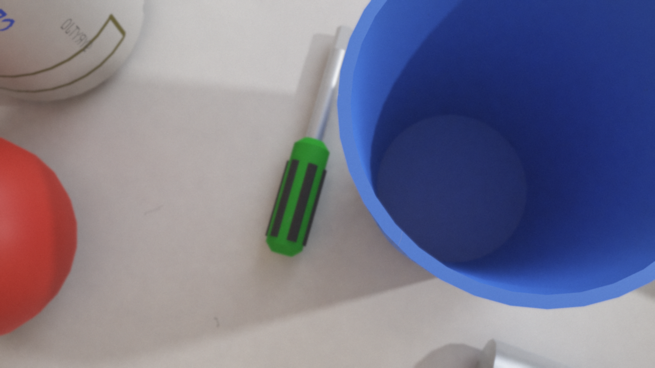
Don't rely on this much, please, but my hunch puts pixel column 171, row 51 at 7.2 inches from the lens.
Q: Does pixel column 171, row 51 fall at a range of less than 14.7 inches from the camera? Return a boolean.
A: true
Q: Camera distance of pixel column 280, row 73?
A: 10.6 inches
